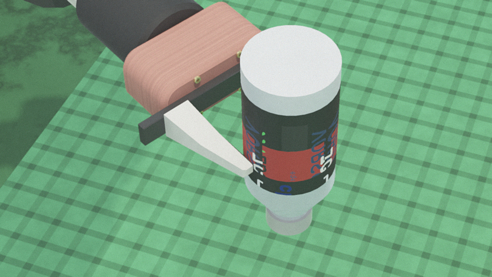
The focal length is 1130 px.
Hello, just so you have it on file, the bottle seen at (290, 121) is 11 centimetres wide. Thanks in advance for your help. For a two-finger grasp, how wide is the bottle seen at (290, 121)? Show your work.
Actual size: about 11.0 cm (your figure)
There's nothing to calculate: the width is 11.0 cm.
